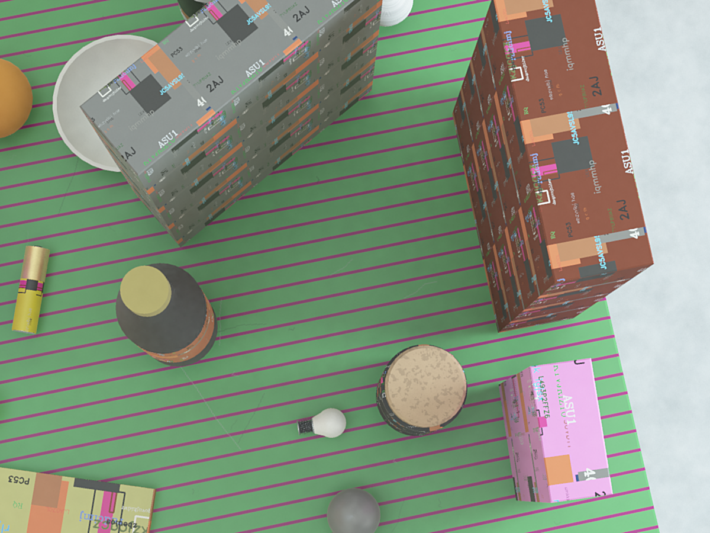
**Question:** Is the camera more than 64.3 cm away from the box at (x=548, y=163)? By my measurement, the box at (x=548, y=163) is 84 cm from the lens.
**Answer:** Yes.

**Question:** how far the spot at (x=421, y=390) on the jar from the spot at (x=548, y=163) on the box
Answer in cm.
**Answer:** 20.3 cm.

